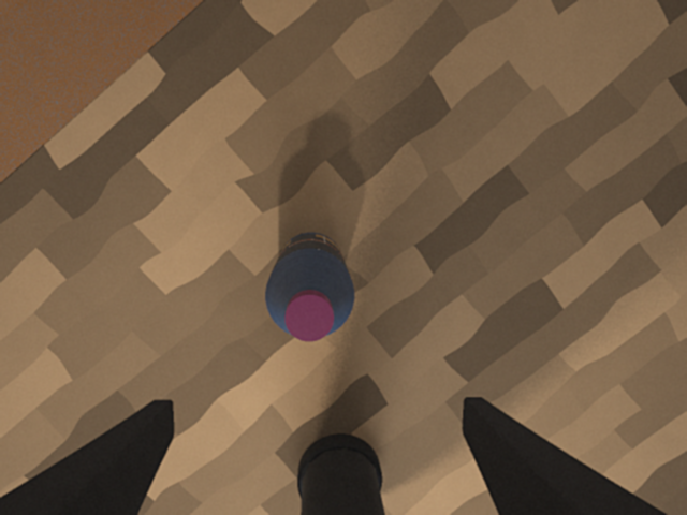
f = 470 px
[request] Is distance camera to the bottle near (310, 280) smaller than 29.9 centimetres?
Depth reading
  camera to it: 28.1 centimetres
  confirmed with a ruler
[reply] yes
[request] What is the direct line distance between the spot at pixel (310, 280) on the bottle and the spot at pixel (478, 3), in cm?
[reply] 28.7
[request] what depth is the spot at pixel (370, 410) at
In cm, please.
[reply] 44.9
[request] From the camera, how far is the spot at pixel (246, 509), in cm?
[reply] 45.8
